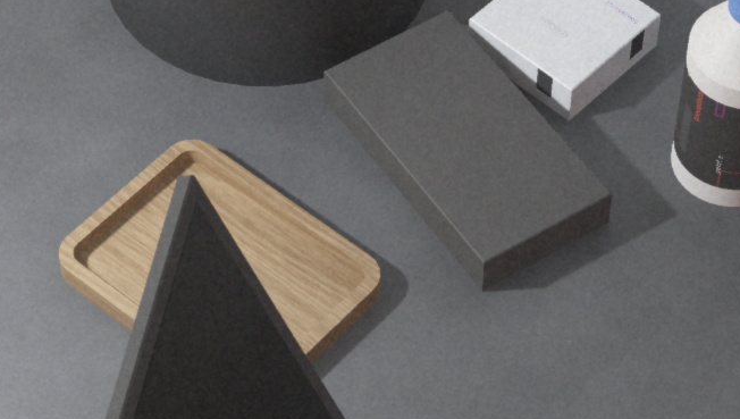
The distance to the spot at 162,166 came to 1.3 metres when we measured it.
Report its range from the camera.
1.3 metres.
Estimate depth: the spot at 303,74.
1.35 metres.
